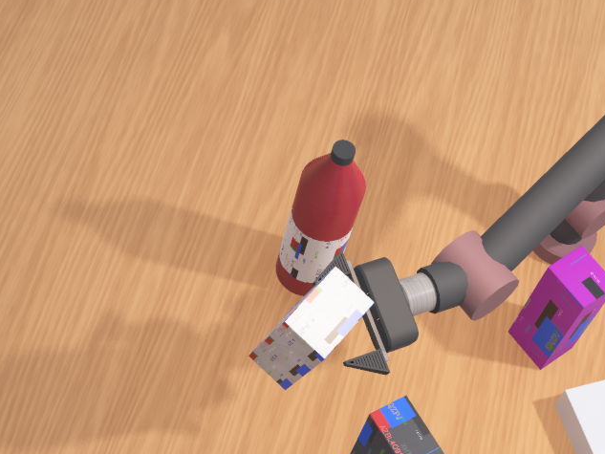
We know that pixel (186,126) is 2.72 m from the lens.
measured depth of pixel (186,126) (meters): 2.72
